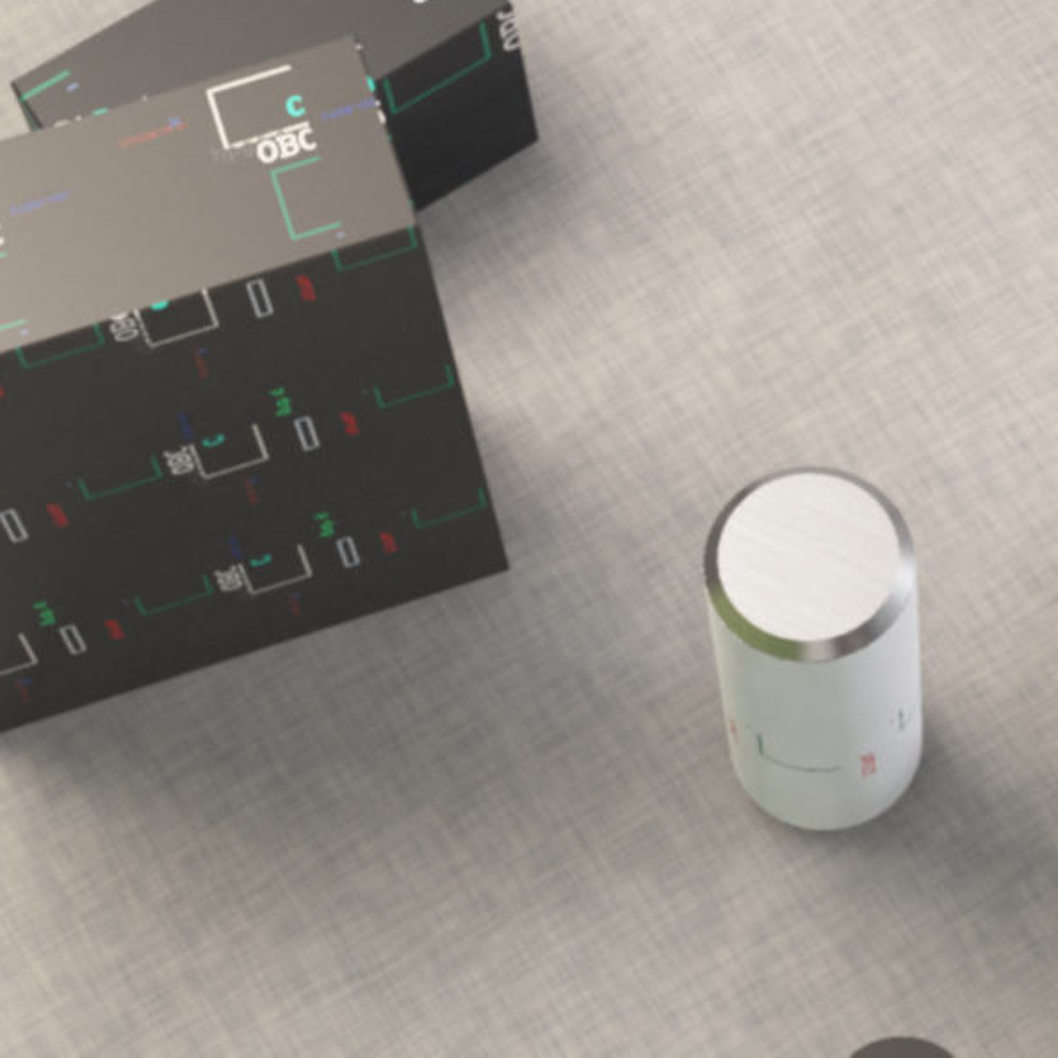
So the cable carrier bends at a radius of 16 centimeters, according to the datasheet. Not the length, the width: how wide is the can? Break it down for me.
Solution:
Depth: about 105.6 cm
Edge pixels: (717, 652), (918, 645)
Size in pixels = sqrt((918 - 717)^2 + (652 - 645)^2) = 201 px
Focal length: about 4190 px
True size = depth * size in pixels / focal length = 105.6 * 201 / 4190 = 5.1 cm
